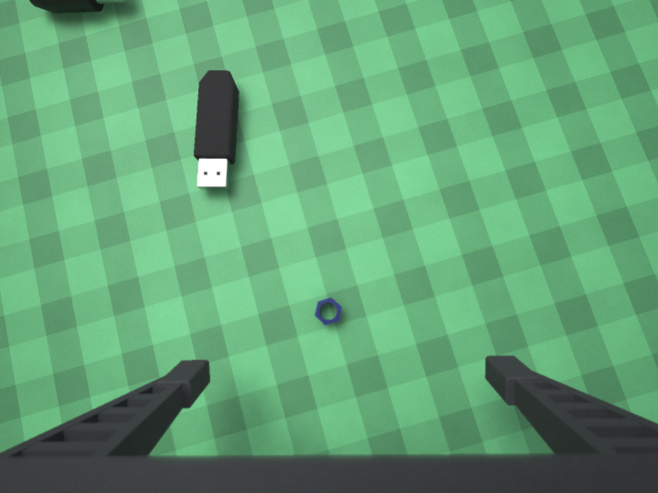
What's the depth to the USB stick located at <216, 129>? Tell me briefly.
It's 16.8 centimetres away.

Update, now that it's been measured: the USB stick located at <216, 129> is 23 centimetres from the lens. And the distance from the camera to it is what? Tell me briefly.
According to the information above, 23 centimetres.

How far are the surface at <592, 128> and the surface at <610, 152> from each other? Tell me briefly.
It comes to 1.7 centimetres.

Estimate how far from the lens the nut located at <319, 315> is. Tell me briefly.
The camera is 22 centimetres from the nut located at <319, 315>.

